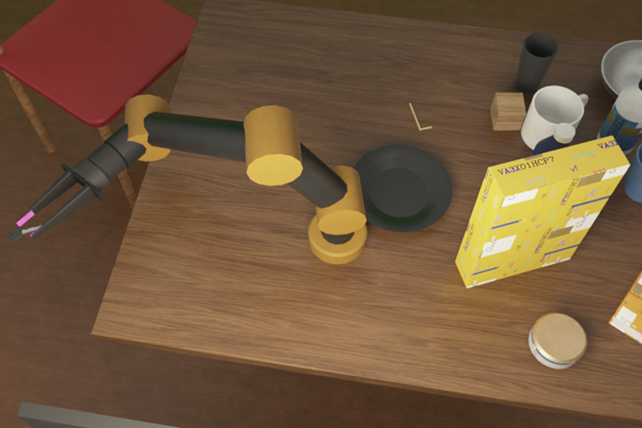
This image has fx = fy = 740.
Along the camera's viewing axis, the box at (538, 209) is 1.062 m out.
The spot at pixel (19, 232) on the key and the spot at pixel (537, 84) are 0.974 m apart.
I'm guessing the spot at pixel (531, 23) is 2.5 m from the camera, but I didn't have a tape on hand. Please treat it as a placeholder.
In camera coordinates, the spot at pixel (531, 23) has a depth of 2.712 m.
